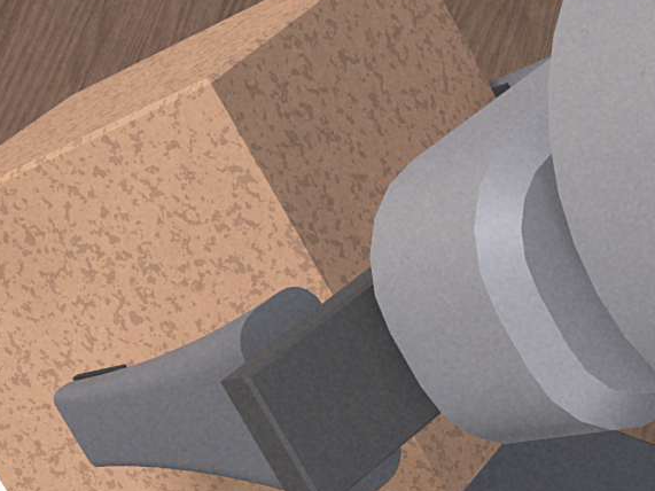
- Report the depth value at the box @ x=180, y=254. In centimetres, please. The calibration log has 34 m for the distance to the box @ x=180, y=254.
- I think there's been a mix-up: it looks like 33.5 centimeters, not 34 m.
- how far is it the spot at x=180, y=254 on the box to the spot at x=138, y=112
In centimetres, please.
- 2.1 centimeters
